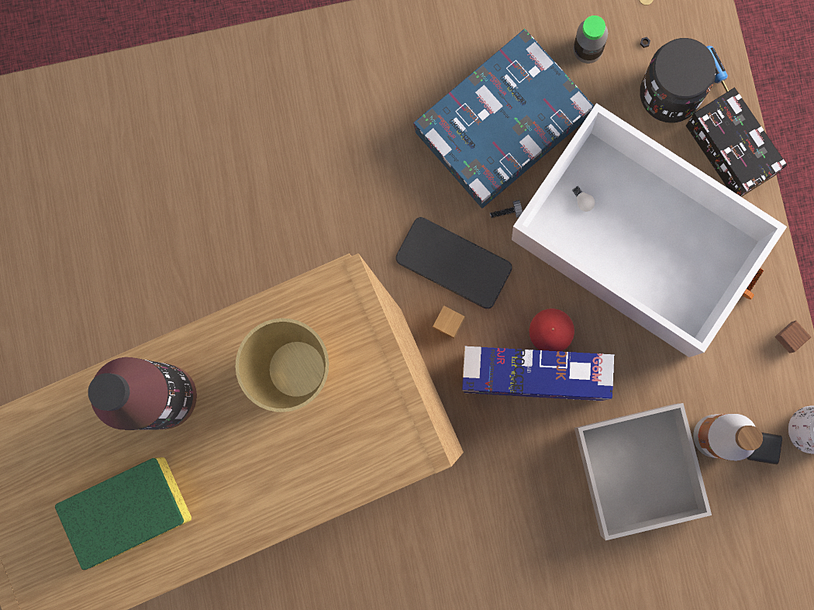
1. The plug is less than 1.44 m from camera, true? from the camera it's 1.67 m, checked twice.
no
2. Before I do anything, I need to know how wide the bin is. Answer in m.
0.16
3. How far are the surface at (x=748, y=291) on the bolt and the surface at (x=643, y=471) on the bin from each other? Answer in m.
0.29
